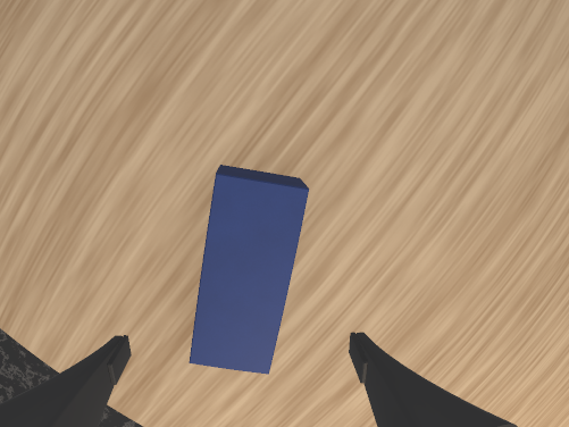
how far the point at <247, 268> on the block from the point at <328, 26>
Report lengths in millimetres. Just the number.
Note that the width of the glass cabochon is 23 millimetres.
150
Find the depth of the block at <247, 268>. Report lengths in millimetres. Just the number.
216
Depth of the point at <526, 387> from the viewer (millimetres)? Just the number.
313
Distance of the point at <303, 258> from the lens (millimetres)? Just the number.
259
